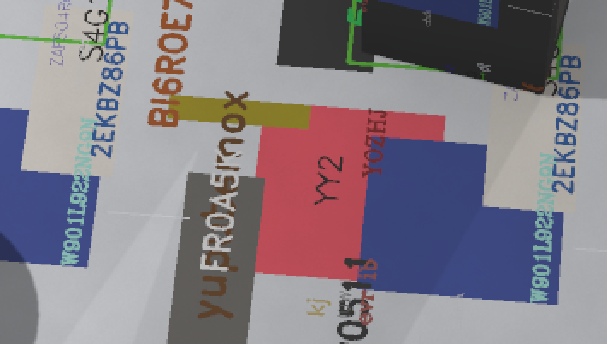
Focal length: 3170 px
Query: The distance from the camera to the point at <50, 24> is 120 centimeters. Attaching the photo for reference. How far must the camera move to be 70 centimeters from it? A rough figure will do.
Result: 50 centimeters.
